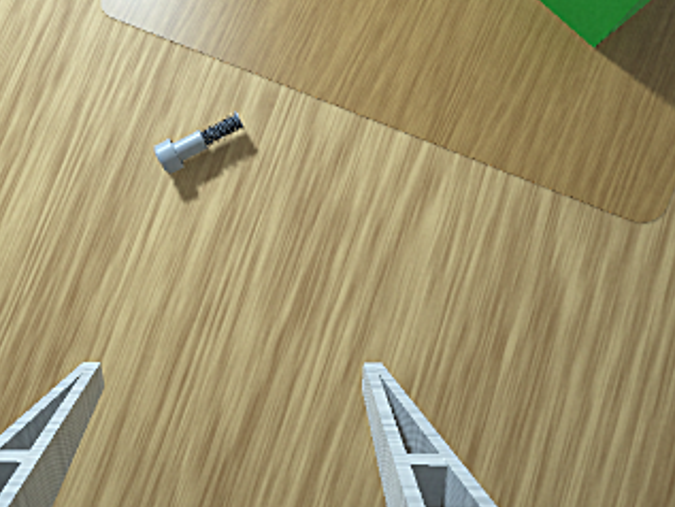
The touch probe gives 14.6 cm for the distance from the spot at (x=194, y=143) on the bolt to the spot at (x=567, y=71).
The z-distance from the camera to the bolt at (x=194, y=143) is 18.8 cm.
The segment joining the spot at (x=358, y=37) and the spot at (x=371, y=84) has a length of 2.1 cm.
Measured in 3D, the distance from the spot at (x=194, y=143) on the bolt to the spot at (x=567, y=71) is 14.6 cm.
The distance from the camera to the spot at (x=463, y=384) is 18.8 cm.
